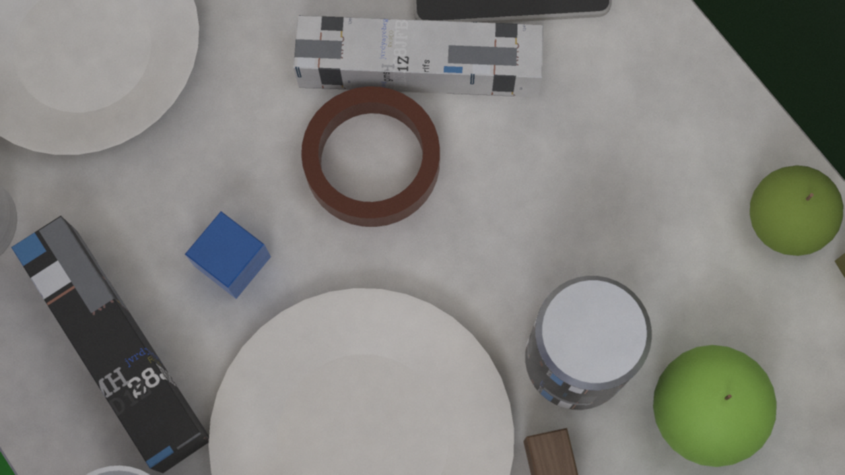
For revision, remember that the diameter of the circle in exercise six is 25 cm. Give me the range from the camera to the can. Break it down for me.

Real size ≈ 7.3 cm
Edges: (544, 301), (627, 383)
Apparent size = √((627 - 544)² + (383 - 301)²) = 117 px
Focal length ≈ 1300 px
Distance = focal length · real size / apparent size = 1300 · 7.3 / 117 = 81.1 cm
